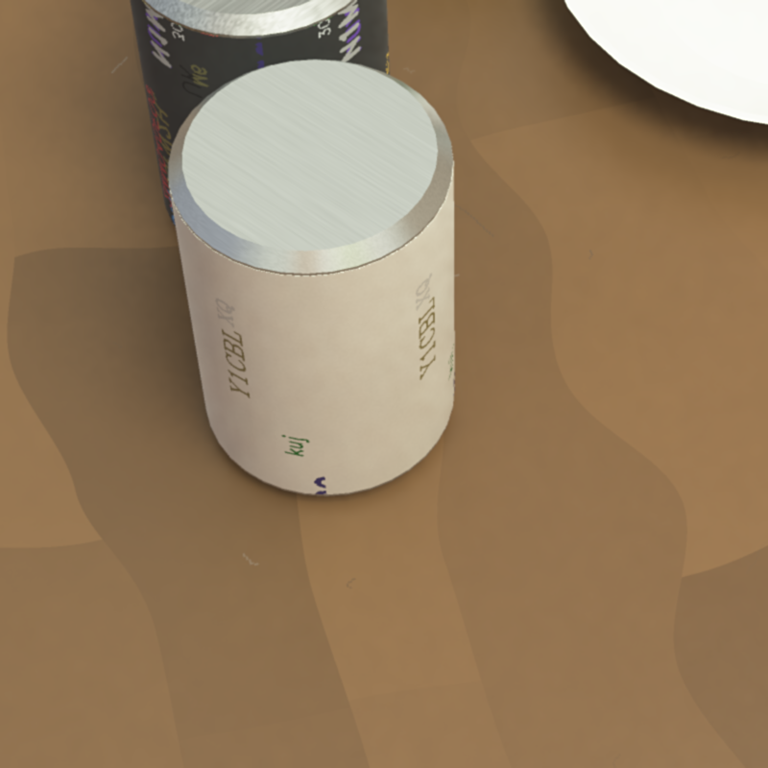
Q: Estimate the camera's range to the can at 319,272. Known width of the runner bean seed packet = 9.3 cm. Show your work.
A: Real span ≈ 7.2 cm
Edges: (184, 277), (453, 277)
Span in pixels = 453 − 184 = 269 px
Focal length ≈ 2140 px
Depth = focal length × real span ÷ span in pixels = 2140 × 7.2 ÷ 269 = 57.3 cm
